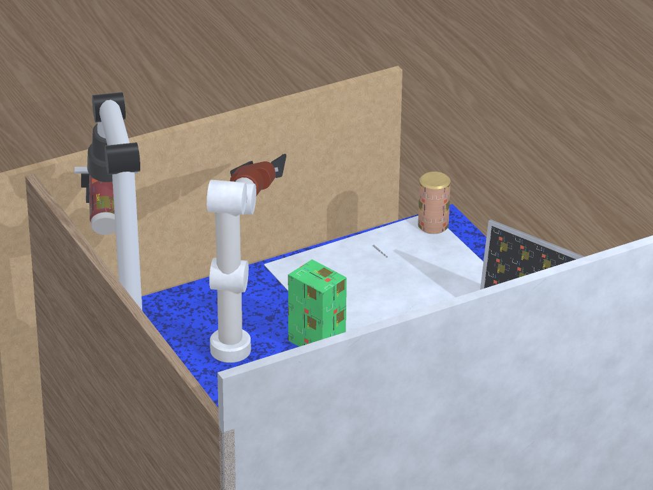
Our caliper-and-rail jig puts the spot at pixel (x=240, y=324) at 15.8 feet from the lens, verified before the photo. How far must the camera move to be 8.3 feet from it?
Going by the figure you gave, it's 7.5 feet.

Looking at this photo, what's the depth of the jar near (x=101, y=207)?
The z-distance from the camera to the jar near (x=101, y=207) is 16.2 feet.

